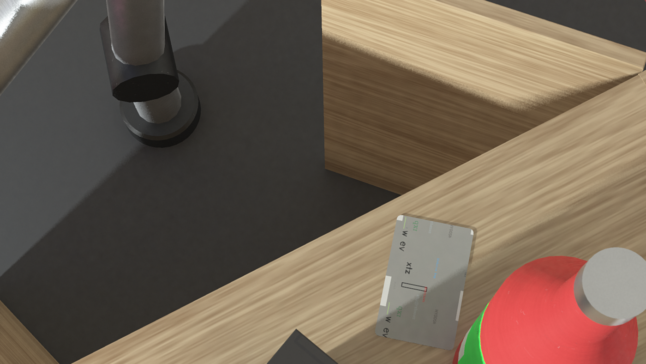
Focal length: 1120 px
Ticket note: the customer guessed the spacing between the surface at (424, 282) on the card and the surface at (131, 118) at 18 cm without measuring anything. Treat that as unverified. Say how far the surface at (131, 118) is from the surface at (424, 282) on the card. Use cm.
63.5 cm

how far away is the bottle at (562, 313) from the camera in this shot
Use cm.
50.3 cm

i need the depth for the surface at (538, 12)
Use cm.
138.5 cm

